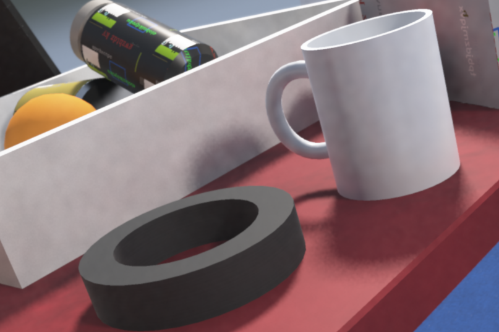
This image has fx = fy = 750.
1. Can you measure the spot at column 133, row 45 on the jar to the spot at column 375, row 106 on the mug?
257 millimeters
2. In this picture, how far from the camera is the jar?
572 millimeters
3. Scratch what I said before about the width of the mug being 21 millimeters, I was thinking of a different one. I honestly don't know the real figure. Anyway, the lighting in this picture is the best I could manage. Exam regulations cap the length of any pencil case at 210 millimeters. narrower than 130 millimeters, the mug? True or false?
True
